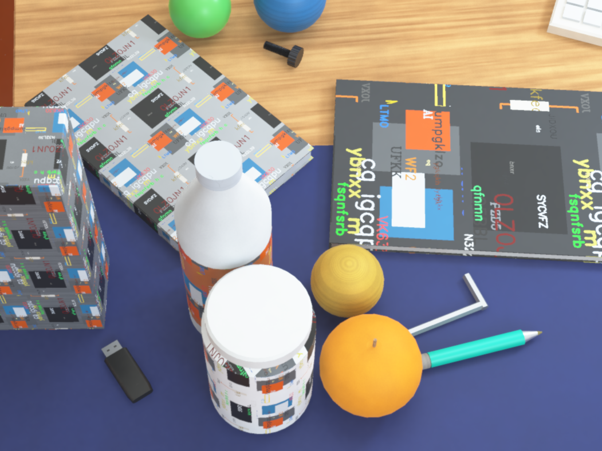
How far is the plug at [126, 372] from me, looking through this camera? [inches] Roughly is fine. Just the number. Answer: 33
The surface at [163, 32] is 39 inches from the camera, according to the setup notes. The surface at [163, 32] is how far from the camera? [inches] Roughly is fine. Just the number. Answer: 39
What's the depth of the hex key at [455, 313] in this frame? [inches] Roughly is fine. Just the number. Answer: 34
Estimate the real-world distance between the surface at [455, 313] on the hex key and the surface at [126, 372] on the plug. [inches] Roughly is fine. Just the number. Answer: 10
